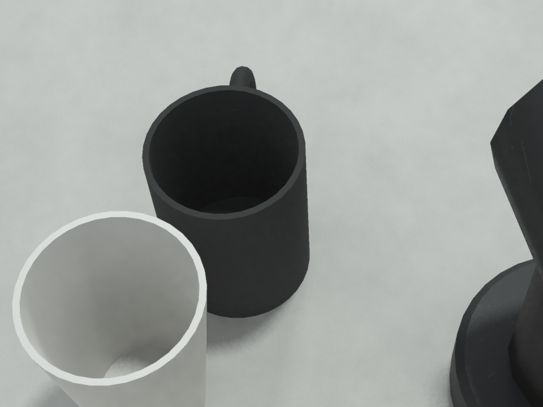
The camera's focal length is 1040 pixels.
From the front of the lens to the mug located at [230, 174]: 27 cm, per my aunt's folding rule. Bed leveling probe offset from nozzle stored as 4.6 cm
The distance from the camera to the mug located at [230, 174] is 27 cm.
